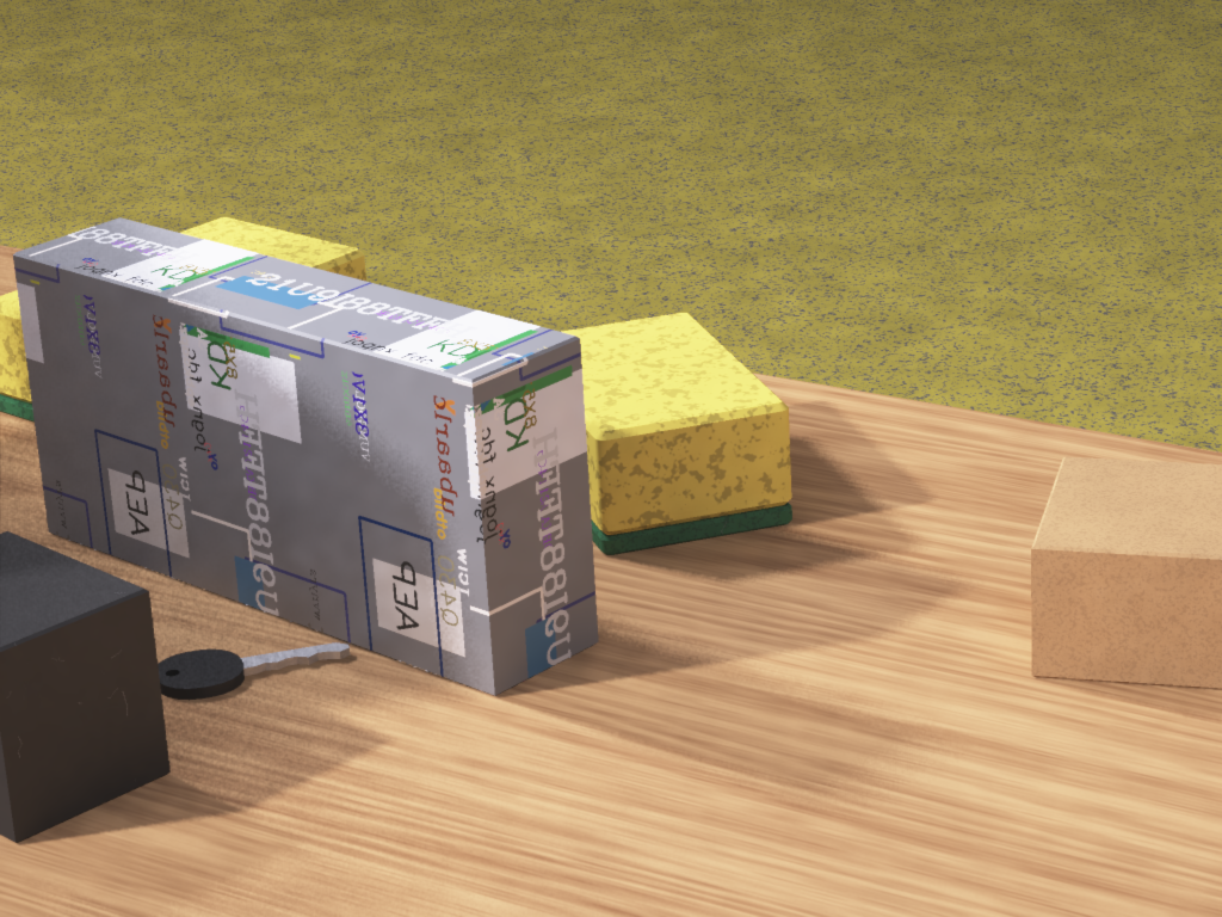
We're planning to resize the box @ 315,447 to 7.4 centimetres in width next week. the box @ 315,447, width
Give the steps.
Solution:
Depth ≈ 89.1 cm
Edges: (263, 611), (350, 277)
Span in the image = √((350 - 263)² + (611 - 277)²) = 345 px
Focal length ≈ 3170 px
Real span = depth · span in the image / focal length = 89.1 · 345 / 3170 = 9.7 cm
